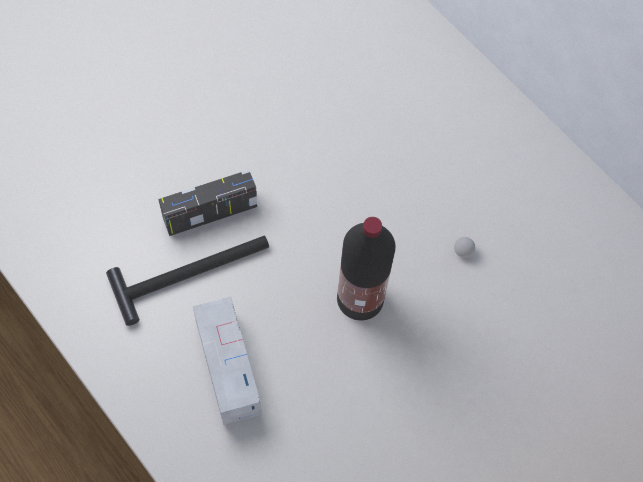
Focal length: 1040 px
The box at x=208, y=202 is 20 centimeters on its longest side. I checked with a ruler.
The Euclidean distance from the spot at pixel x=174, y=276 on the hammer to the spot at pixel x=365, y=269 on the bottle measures 45 centimeters.
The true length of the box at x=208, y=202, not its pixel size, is 20 centimeters.
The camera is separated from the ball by 217 centimeters.
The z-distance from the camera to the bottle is 190 centimeters.
